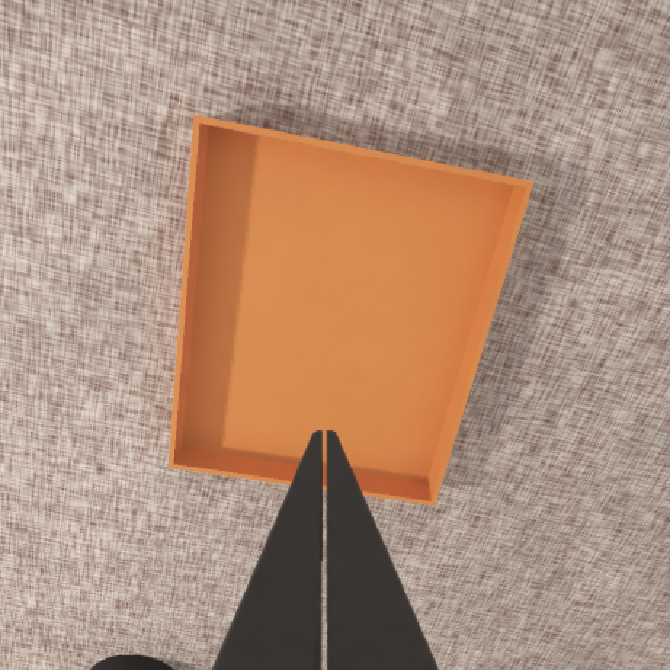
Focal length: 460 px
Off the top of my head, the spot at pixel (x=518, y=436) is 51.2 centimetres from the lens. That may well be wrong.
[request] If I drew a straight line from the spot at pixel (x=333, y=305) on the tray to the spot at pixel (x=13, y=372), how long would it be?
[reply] 21.4 centimetres
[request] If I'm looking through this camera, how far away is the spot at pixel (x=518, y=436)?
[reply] 32.2 centimetres
